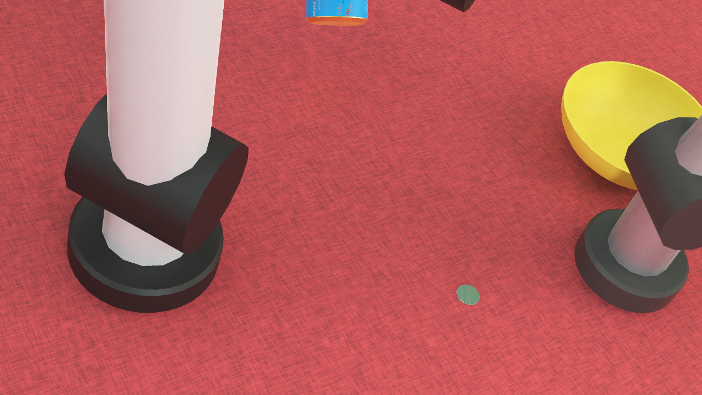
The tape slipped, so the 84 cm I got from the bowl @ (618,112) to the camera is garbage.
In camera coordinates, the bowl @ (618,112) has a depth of 134.5 cm.
